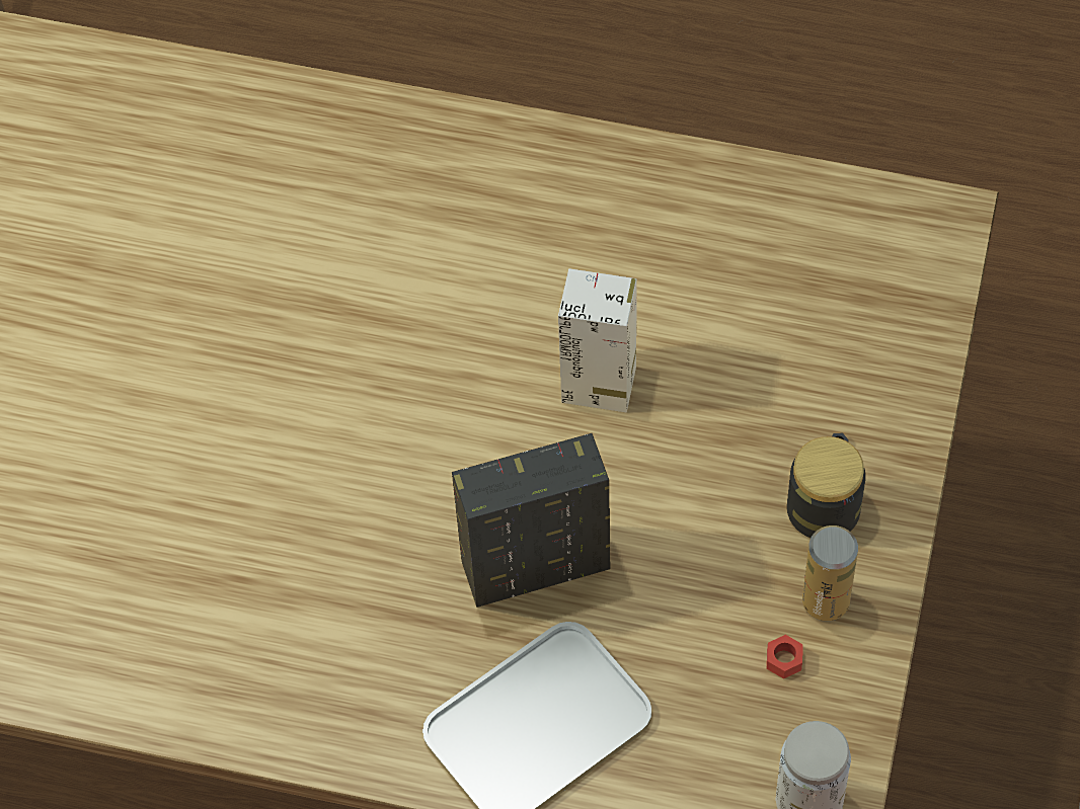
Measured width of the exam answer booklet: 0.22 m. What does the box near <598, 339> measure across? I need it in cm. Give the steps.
Distance from the camera: about 307.6 cm
Endpoints: (559, 340), (635, 341)
Apparent size = sqrt((635 - 559)^2 + (341 - 340)^2) = 76 px
Focal length: about 2770 px
Real size = distance from the camera * apparent size / focal length = 307.6 * 76 / 2770 = 8.4 cm
